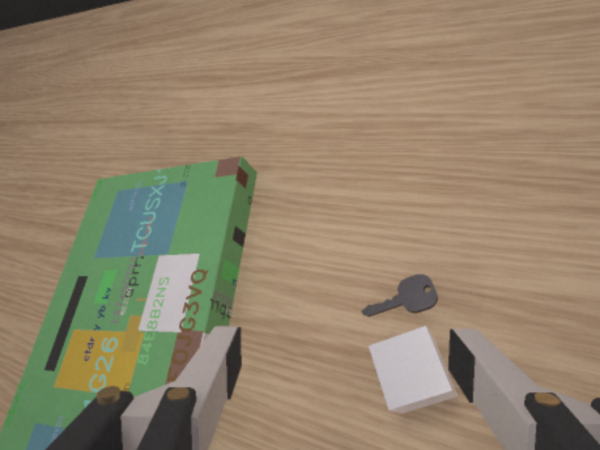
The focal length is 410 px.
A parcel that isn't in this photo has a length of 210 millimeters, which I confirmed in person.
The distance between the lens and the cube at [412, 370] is 195 millimeters.
